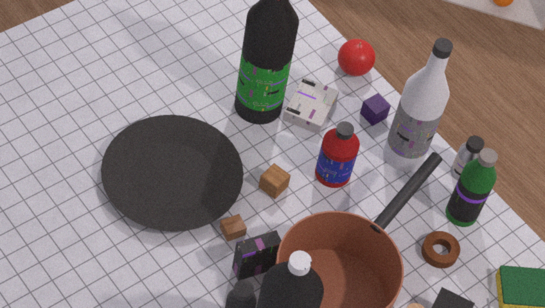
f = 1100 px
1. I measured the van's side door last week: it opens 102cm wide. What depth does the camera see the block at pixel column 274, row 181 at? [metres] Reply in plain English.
1.88 m, roughly.
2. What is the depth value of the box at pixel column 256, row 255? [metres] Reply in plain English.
The box at pixel column 256, row 255 sits about 1.75 m away.
